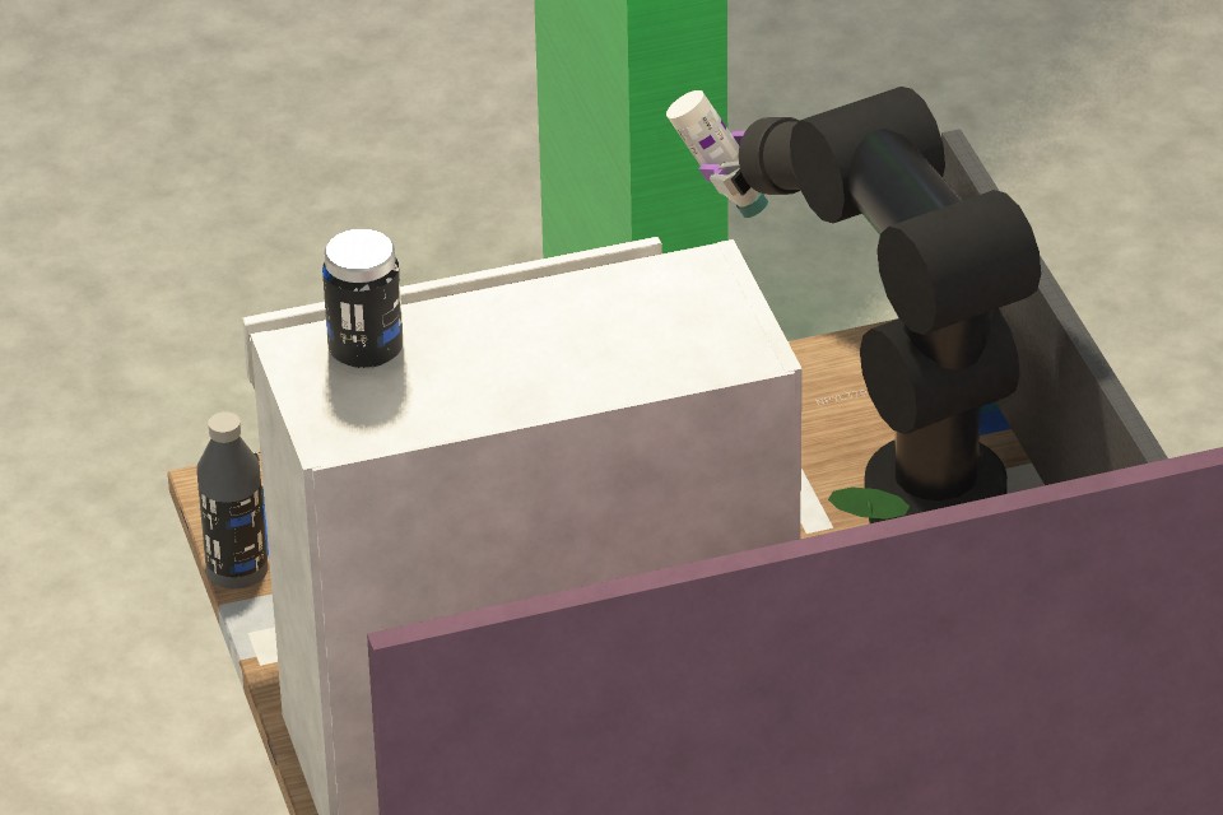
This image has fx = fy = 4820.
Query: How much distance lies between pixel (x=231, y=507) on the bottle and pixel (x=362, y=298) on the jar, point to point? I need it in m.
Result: ~0.51 m
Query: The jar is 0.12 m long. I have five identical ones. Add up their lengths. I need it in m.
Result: 0.6 m
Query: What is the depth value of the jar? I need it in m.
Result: ~4.12 m
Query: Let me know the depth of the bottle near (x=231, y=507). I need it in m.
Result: ~4.57 m
